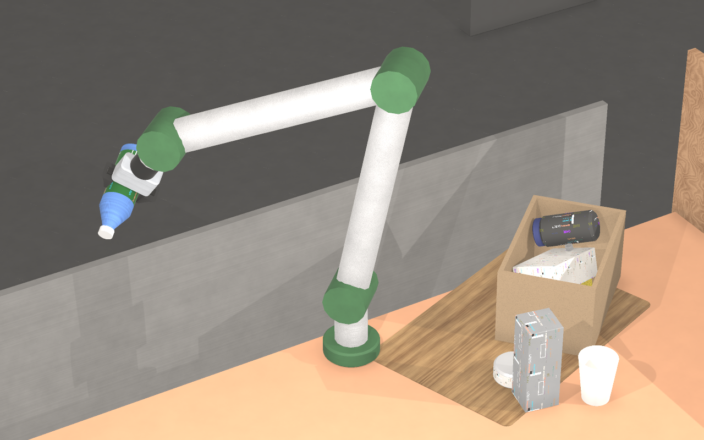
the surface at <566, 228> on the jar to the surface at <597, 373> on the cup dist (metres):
0.41
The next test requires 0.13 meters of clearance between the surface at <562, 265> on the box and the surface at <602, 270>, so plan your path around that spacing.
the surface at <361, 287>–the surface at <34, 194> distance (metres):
2.37
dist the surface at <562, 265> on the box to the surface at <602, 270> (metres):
0.09
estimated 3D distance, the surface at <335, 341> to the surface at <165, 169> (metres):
0.53
